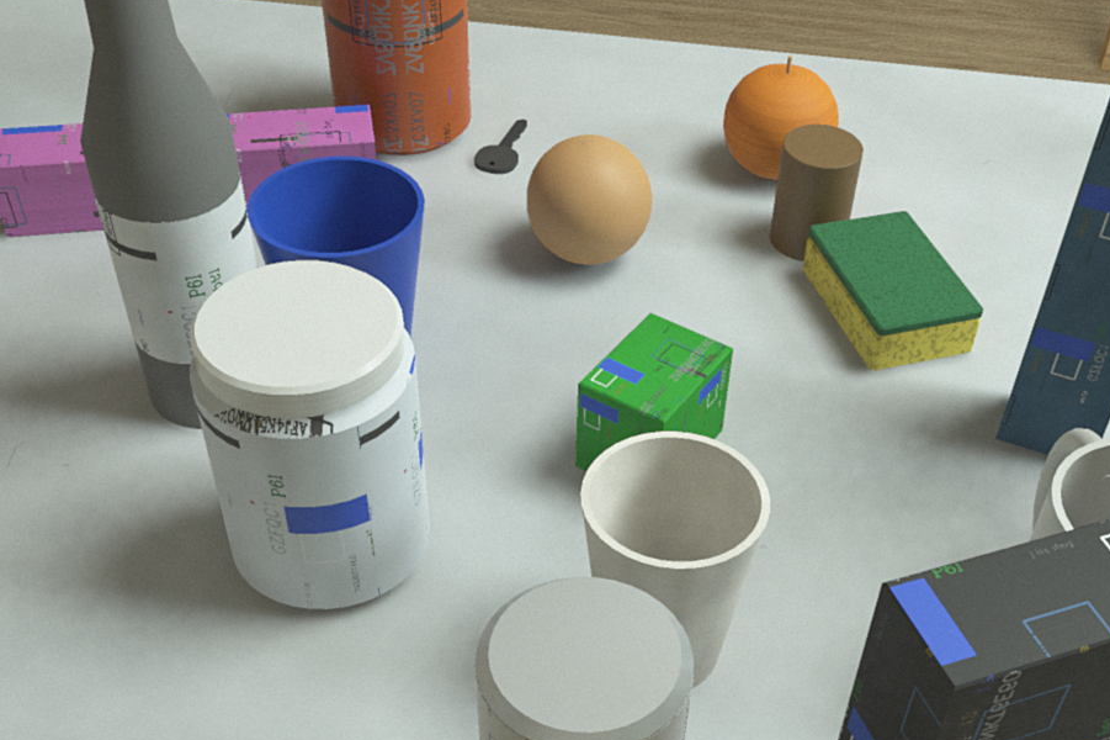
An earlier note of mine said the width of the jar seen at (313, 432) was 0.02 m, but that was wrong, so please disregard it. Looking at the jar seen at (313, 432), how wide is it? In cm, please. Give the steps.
Distance from the camera ≈ 52.9 cm
Opposite edges: (210, 459), (420, 408)
Size in pixels = √((420 - 210)² + (459 - 408)²) = 216 px
Focal length ≈ 1380 px
Actual size = distance from the camera × size in pixels / focal length = 52.9 × 216 / 1380 = 8.3 cm
